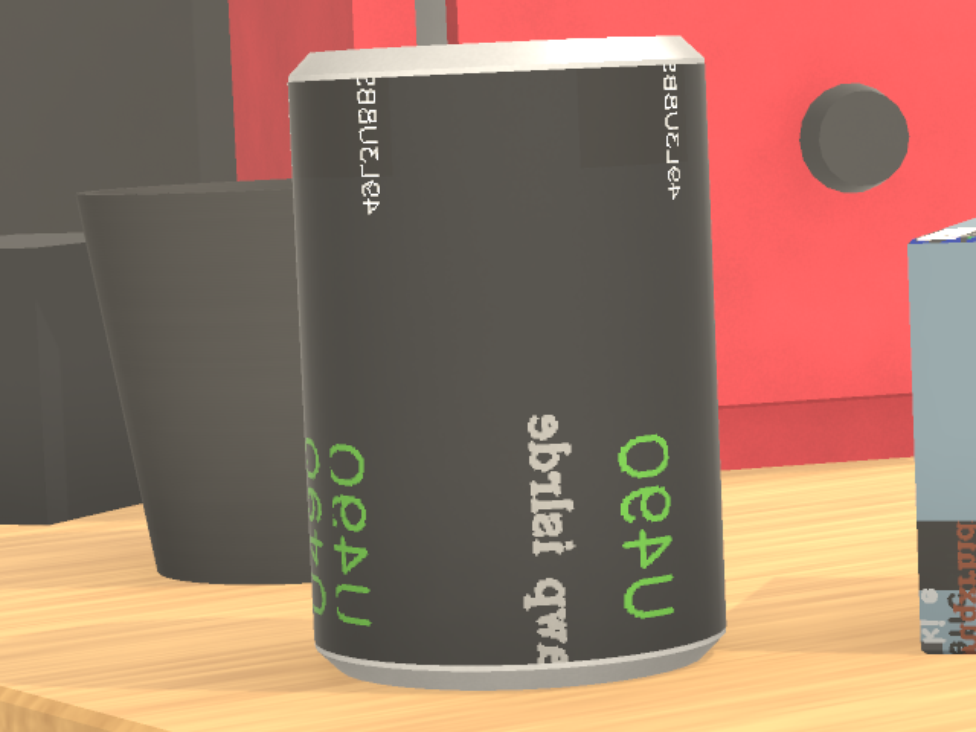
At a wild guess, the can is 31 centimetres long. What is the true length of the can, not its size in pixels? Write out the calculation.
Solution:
Distance ≈ 58.1 cm
Edge pixels: (495, 43), (522, 688)
Size in the image = √((522 - 495)² + (688 - 43)²) = 646 px
Focal length ≈ 3450 px
True size = distance · size in the image / focal length = 58.1 · 646 / 3450 = 10.9 cm
